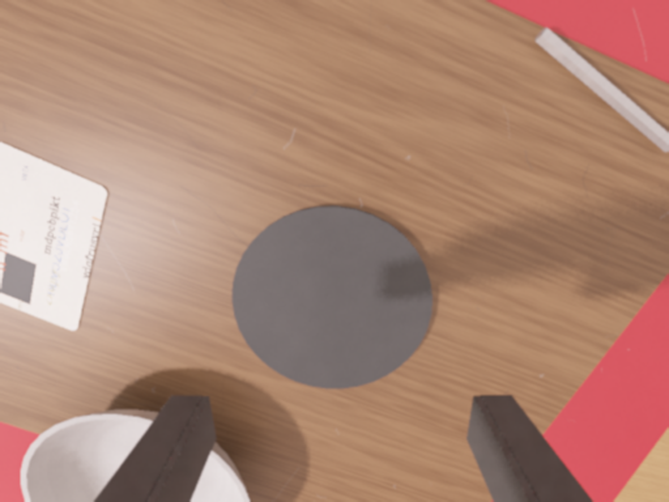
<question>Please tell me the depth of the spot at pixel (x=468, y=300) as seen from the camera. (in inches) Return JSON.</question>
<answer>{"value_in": 6}</answer>
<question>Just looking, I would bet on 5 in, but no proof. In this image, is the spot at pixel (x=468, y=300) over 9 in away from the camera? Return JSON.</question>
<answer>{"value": false}</answer>
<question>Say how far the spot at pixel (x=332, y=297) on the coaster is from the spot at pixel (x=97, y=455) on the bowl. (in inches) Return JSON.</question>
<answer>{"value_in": 7}</answer>
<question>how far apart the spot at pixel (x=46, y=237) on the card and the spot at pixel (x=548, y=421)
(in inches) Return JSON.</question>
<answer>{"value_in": 11}</answer>
